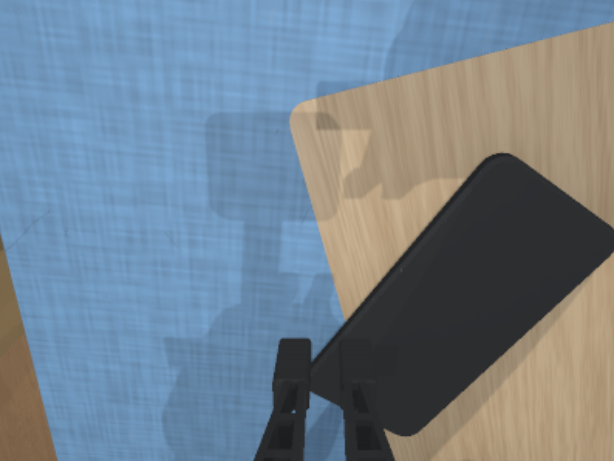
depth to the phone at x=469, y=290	7.6in
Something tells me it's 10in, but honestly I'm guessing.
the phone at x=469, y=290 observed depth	7.6in
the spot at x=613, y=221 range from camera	7.2in
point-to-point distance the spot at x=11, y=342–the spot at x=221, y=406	22.3in
